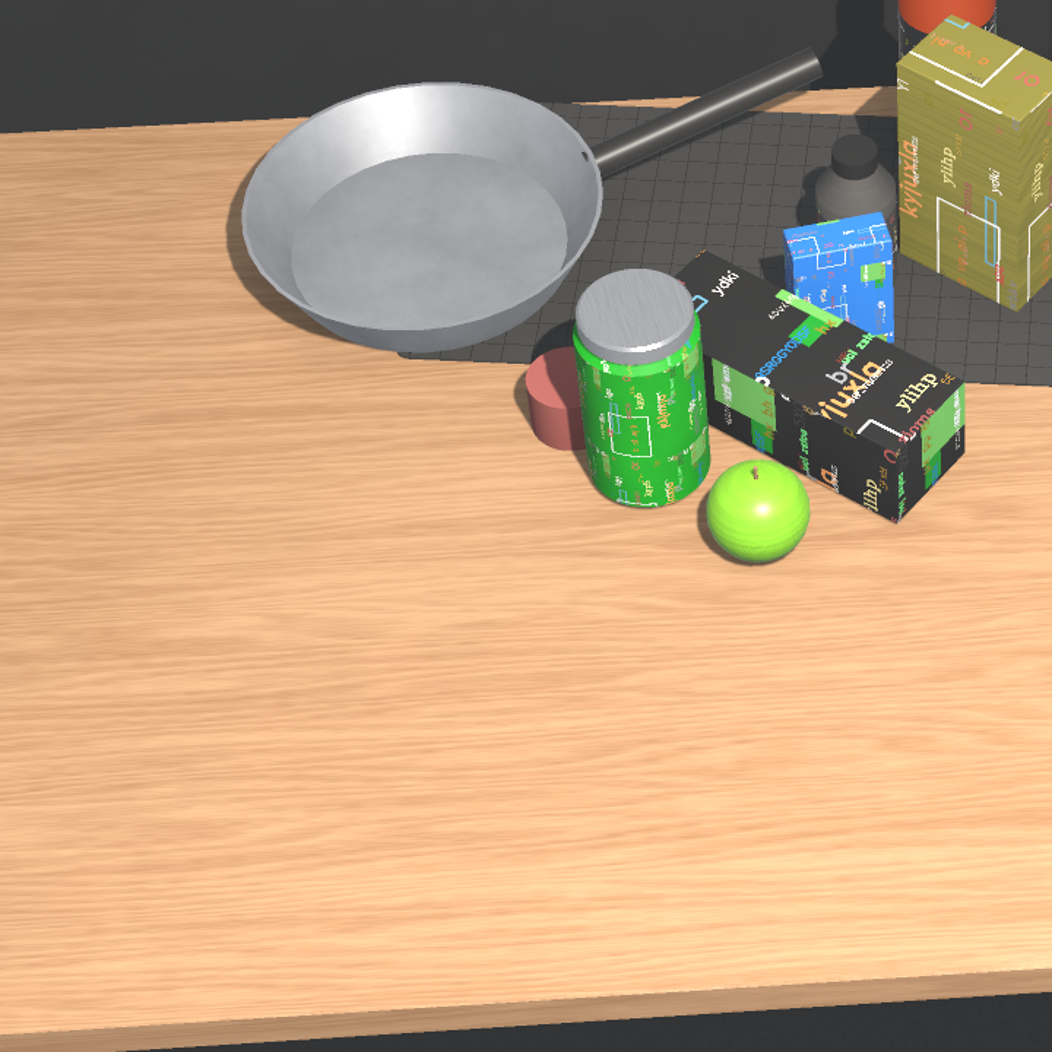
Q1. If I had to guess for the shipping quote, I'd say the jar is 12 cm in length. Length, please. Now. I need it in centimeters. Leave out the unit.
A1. 16

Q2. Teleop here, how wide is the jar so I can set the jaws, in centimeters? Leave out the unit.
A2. 8

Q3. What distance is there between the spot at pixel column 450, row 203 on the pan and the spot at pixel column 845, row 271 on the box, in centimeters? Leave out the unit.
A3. 31

